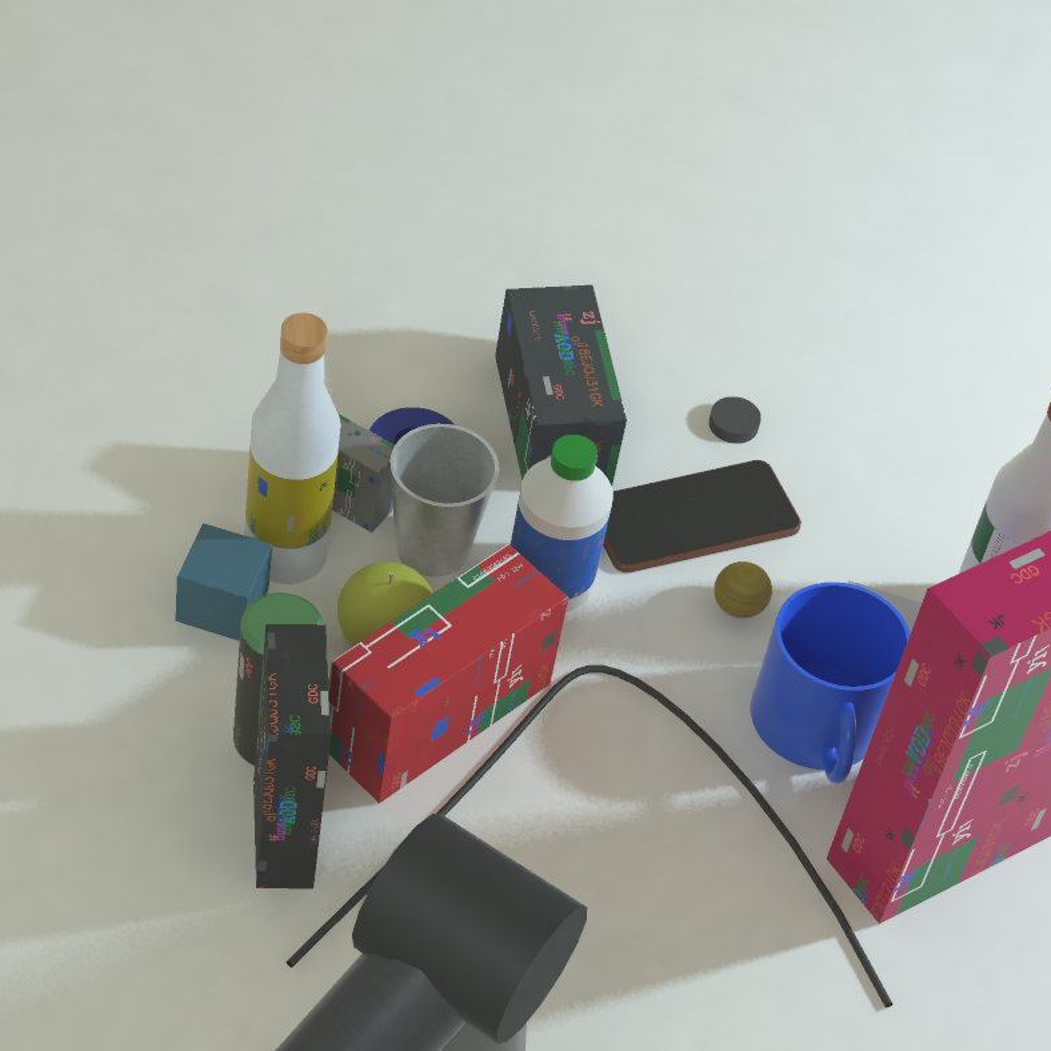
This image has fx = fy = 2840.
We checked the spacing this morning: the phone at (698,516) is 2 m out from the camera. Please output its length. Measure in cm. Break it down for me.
Distance from the camera ≈ 200.0 cm, as given
Edges: (606, 535), (786, 494)
Size in the image = √((786 - 606)² + (535 - 494)²) = 185 px
Physical size = distance from the camera · size in the image / focal length = 200.0 · 185 / 2840 = 13.0 cm
